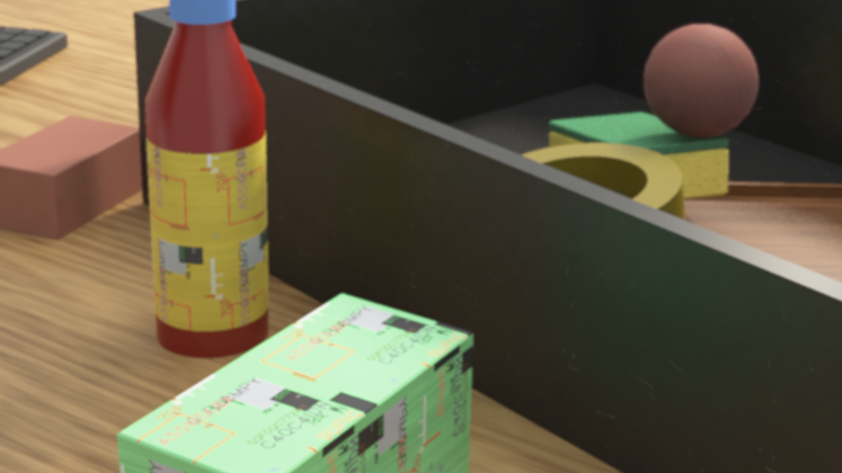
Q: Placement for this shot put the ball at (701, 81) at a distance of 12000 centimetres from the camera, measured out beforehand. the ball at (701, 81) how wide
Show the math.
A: 12000 centimetres can't be right, so I'll go by the picture.
Depth ≈ 86.1 cm
Edges: (645, 81), (758, 81)
Apparent size = 758 − 645 = 113 px
Focal length ≈ 1490 px
Real size = depth × apparent size / focal length = 86.1 × 113 / 1490 = 6.5 cm
